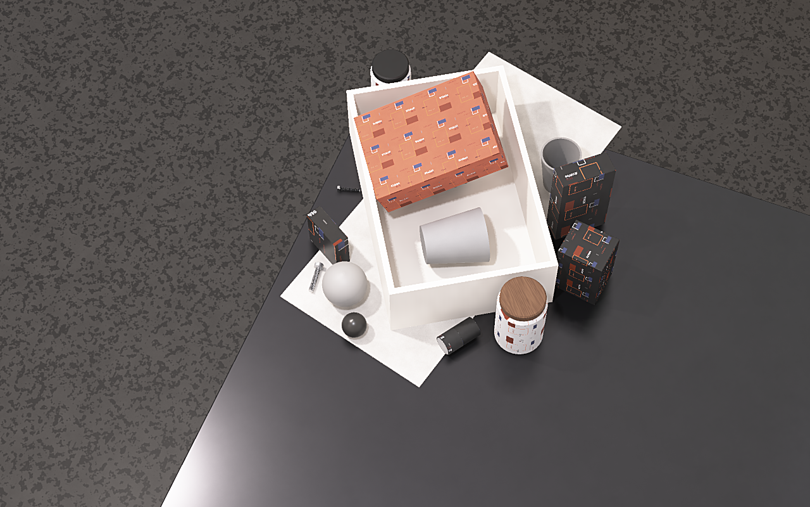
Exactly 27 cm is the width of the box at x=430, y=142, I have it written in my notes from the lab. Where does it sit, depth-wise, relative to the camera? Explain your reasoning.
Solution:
Physical size ~ 27.0 cm, as given
Edge pixels: (367, 165), (492, 118)
Size in the image = sqrt((492 - 367)**2 + (165 - 118)**2) = 134 px
Focal length ~ 1490 px
Distance from the camera = focal length * physical size / size in the image = 1490 * 27.0 / 134 = 300.2 cm
